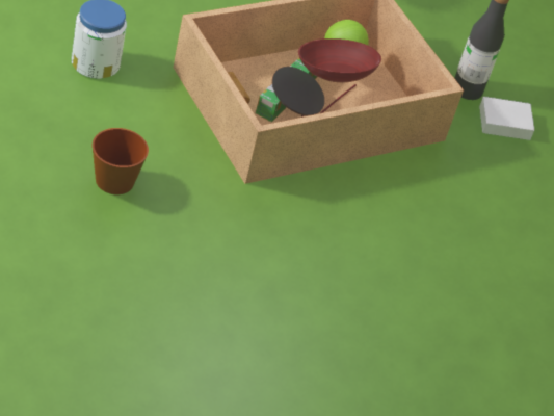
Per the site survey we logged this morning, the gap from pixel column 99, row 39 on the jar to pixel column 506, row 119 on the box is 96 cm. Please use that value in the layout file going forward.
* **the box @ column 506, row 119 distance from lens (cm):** 368
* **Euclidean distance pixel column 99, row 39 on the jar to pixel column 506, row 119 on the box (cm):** 96
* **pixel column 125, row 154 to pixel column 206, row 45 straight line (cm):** 32
